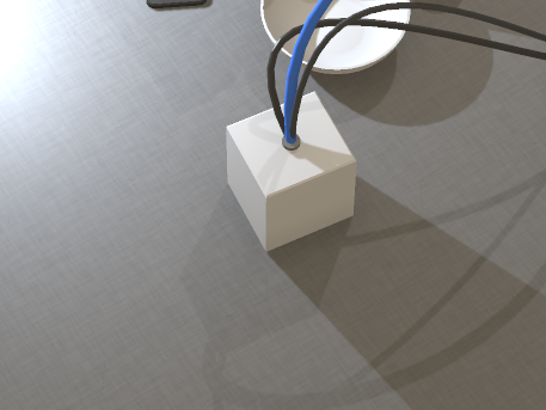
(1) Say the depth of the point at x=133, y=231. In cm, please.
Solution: 260 cm.
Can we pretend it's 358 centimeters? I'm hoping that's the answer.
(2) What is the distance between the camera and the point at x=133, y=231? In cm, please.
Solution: 260 cm.
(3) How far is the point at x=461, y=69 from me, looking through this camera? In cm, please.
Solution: 271 cm.
